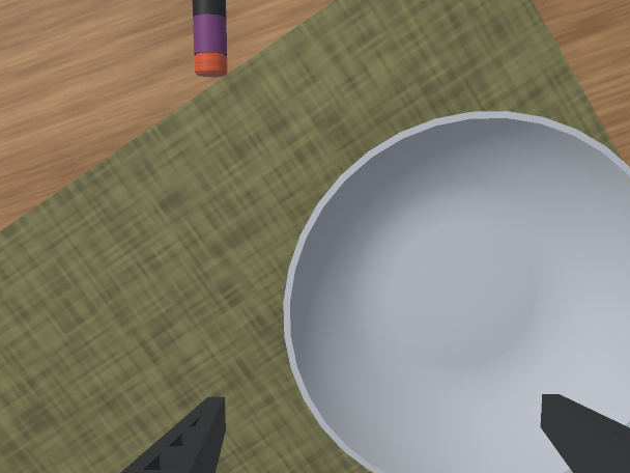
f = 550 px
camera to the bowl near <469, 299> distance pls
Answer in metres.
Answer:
It's 0.291 meters away.
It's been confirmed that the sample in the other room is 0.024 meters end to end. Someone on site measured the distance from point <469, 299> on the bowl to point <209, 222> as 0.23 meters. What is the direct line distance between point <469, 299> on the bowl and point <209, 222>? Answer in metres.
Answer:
Using the given value, 0.23 meters.
